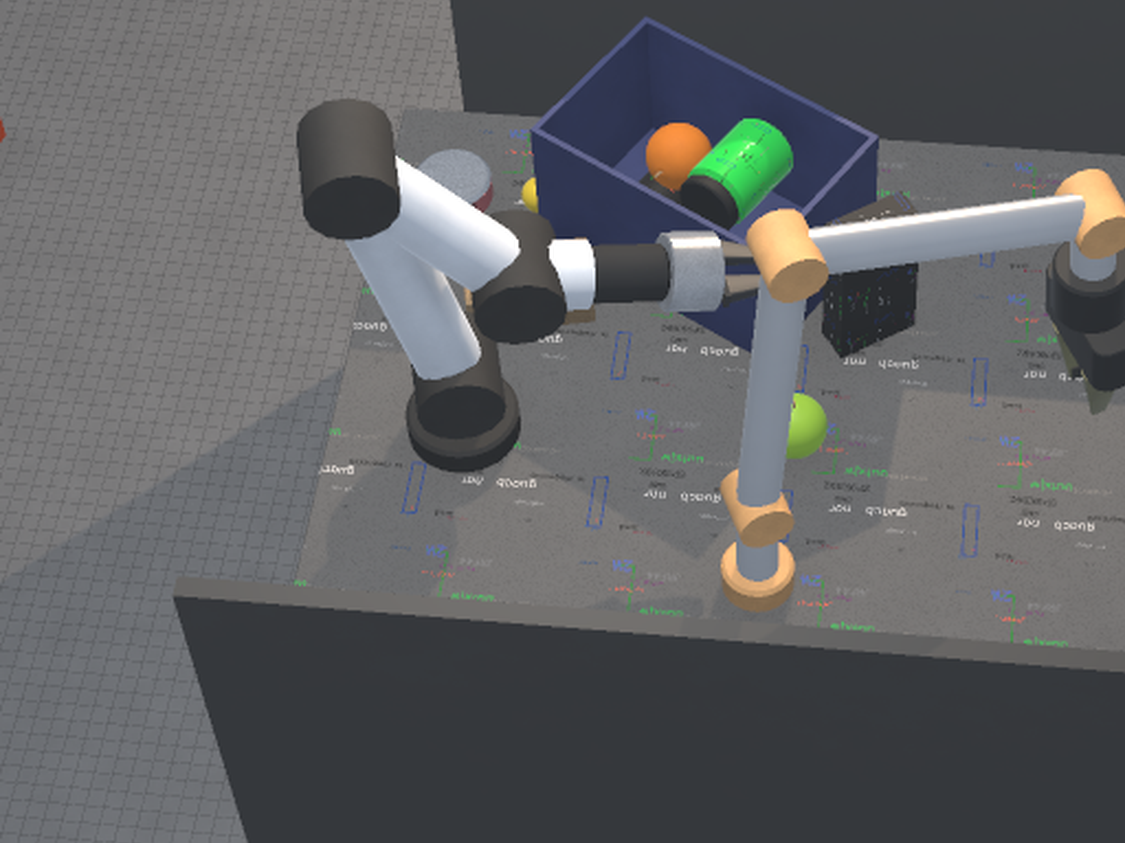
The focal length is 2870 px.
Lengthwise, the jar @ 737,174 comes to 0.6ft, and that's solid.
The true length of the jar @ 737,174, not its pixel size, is 0.6ft.
